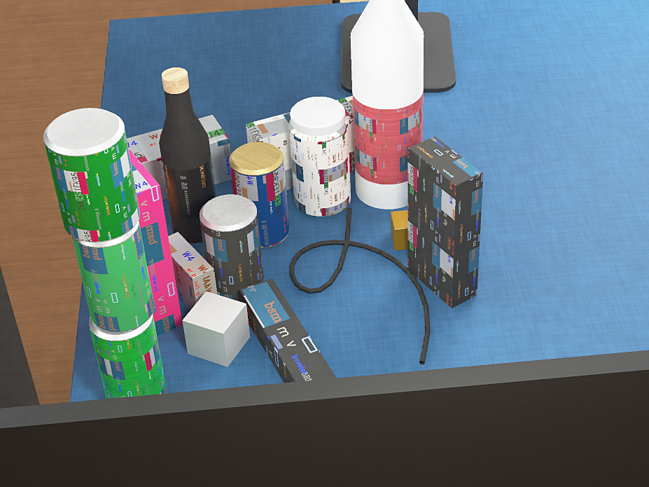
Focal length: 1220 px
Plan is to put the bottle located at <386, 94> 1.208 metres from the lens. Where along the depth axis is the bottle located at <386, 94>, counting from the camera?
Close to 1.473 metres.
